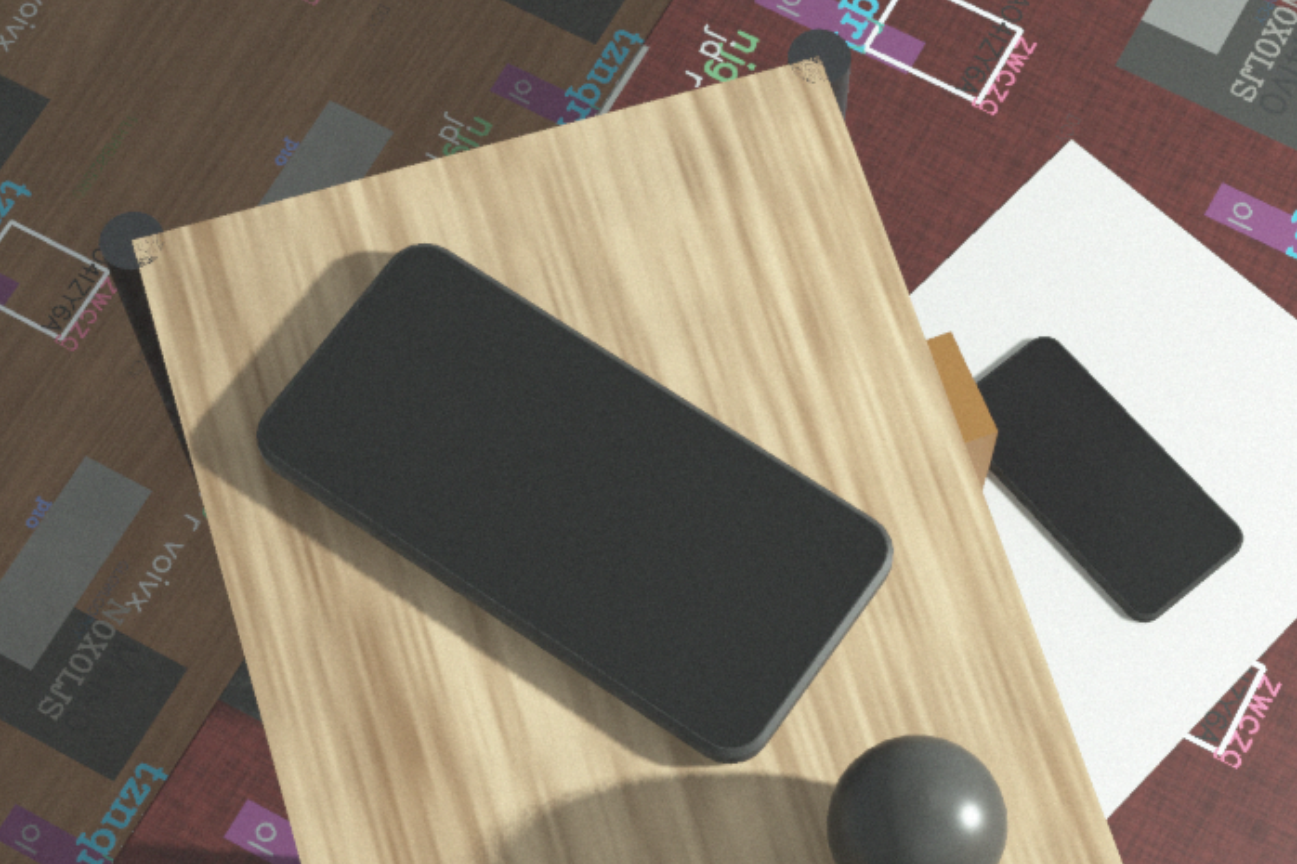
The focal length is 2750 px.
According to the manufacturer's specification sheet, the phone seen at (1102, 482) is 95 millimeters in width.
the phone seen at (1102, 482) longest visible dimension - 196 millimeters
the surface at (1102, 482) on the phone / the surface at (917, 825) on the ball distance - 1003 millimeters
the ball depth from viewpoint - 810 millimeters
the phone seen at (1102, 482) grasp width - 95 millimeters
